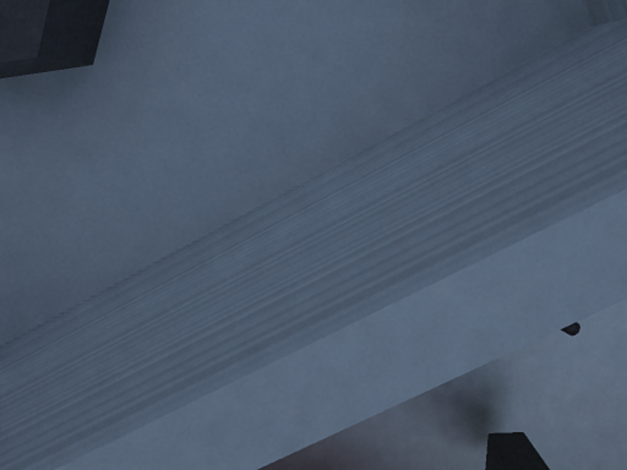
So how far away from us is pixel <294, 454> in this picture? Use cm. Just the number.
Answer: 12
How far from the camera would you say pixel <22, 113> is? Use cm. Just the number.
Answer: 9
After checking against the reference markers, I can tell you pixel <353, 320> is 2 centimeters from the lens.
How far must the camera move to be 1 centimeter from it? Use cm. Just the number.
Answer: 1
